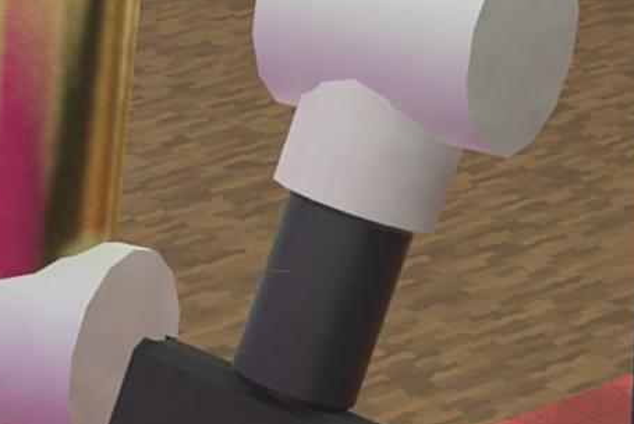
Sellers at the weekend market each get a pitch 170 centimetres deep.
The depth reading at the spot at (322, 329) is 109.3 centimetres.
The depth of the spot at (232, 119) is 381.4 centimetres.
